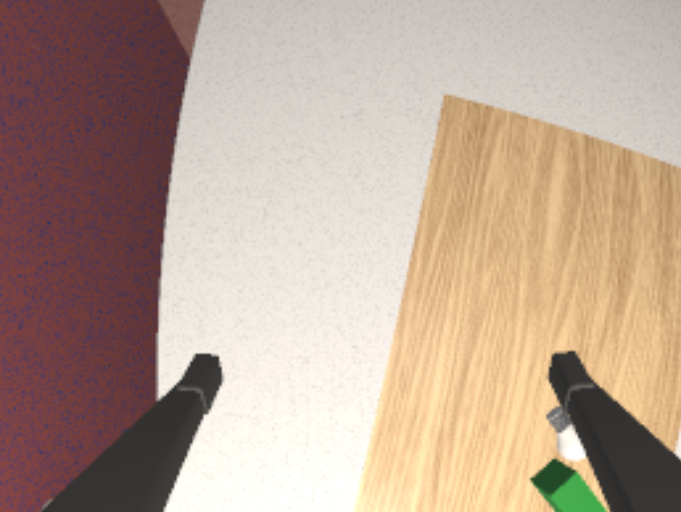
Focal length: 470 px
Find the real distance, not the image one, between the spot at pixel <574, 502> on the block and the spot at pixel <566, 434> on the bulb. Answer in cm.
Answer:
A string stretched from the spot at pixel <574, 502> on the block to the spot at pixel <566, 434> on the bulb would measure 6.1 cm.
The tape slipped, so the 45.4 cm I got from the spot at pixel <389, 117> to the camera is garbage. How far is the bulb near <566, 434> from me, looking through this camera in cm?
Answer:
The bulb near <566, 434> sits 34.3 cm from the camera.
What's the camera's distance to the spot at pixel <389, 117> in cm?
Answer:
In camera coordinates, the spot at pixel <389, 117> has a depth of 41.3 cm.
